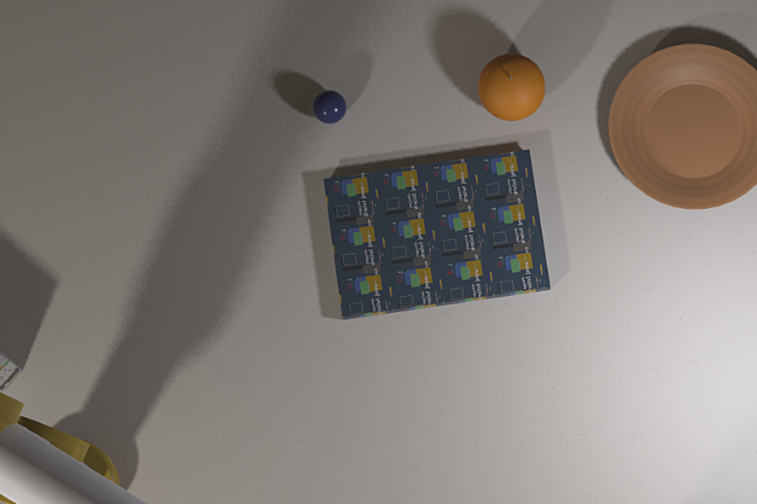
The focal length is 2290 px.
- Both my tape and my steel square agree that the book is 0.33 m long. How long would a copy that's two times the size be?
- 0.66 m.
